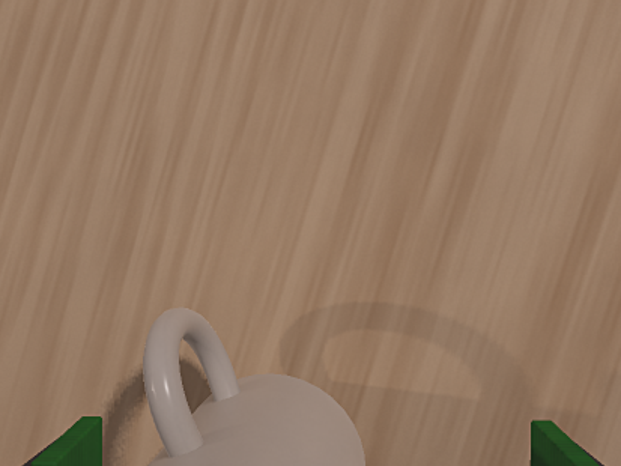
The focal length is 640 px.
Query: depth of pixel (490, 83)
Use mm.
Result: 236 millimetres
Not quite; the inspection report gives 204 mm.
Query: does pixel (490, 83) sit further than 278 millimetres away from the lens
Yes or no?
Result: no
